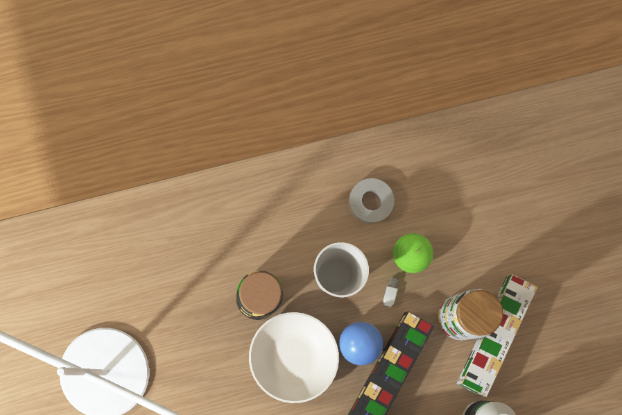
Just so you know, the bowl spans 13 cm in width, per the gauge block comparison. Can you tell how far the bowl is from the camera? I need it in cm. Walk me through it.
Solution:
True size = 13.0 cm (as stated)
Edge pixels: (249, 357), (338, 357)
Size in pixels = 338 - 249 = 89 px
Focal length ≈ 1100 px
Depth = focal length * true size / size in pixels = 1100 * 13.0 / 89 = 160.7 cm
